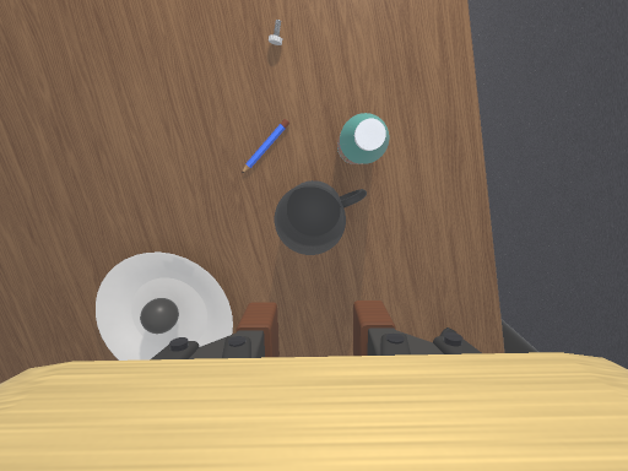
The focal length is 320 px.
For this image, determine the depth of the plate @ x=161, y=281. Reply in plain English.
54.2 cm or so.

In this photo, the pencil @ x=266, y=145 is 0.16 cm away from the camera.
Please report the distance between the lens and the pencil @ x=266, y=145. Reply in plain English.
It looks closer to 48.3 cm, so I'd double-check that 0.16 cm.

